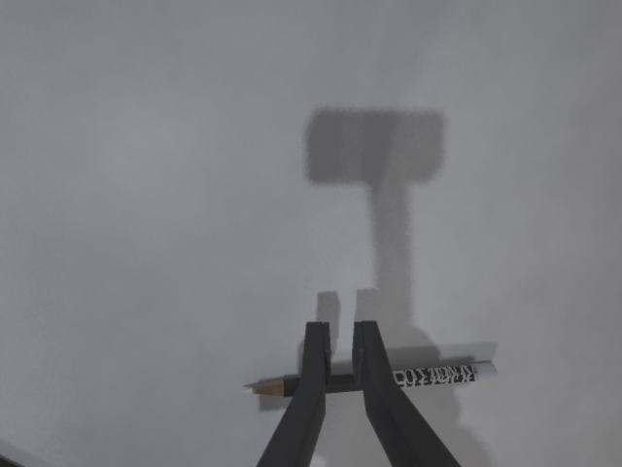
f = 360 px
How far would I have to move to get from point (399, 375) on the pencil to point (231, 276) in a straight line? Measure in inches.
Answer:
~4.2 inches
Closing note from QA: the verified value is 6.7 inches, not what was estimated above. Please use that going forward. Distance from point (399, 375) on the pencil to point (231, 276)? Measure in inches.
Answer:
6.7 inches
